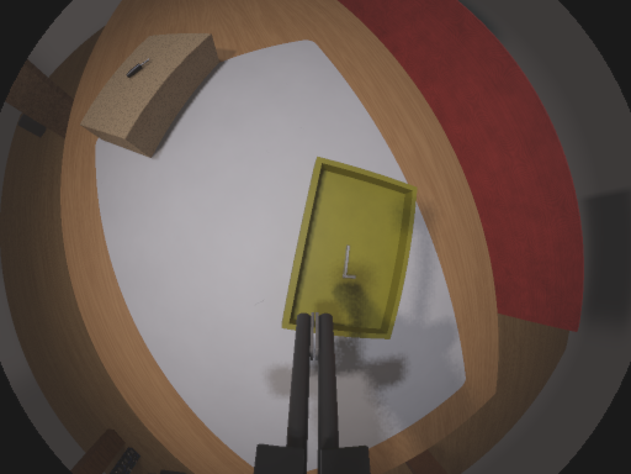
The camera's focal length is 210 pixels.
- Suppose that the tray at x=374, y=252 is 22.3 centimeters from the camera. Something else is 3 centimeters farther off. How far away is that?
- 25.3 centimeters
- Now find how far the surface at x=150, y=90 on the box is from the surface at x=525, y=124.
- 67.8 centimeters
